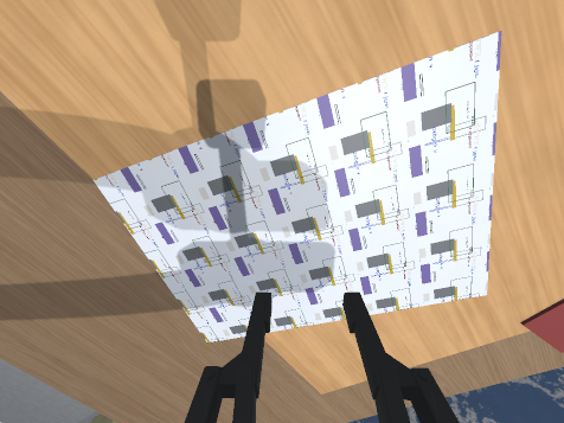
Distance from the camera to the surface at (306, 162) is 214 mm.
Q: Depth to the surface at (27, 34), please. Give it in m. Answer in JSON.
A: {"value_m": 0.186}
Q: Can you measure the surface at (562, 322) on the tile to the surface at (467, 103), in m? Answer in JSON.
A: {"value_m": 0.3}
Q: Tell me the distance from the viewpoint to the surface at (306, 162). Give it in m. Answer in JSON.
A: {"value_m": 0.214}
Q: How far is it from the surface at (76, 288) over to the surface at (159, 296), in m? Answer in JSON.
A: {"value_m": 0.113}
